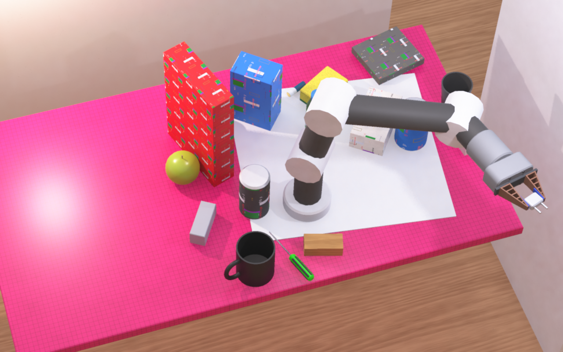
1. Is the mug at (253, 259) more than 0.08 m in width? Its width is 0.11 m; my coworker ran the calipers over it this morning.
Yes
